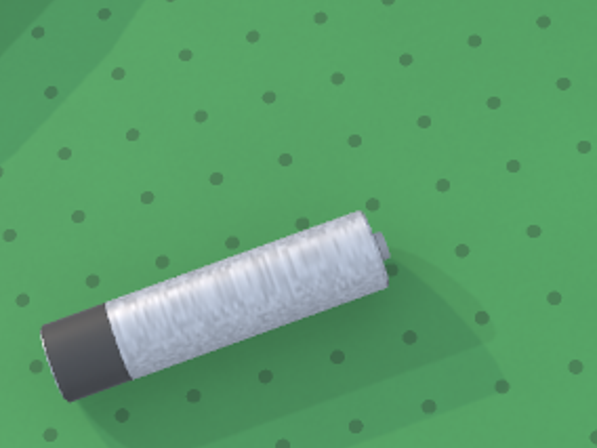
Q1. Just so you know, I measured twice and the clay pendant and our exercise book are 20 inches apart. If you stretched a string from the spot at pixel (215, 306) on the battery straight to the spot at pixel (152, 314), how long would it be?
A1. 0.3 inches

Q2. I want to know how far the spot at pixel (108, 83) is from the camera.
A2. 12.7 inches

